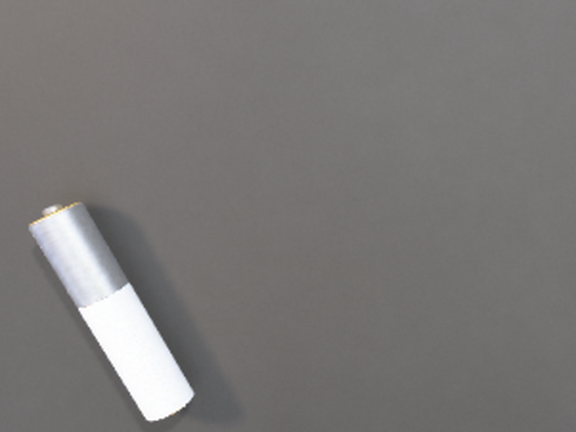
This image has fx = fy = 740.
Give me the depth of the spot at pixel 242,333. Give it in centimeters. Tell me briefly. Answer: Depth: 15.3 cm.
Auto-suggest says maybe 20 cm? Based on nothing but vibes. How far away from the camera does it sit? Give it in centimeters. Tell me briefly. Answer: About 15.3 cm.
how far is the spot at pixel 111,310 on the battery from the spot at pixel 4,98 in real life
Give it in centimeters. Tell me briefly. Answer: Looks like 4.3 cm.
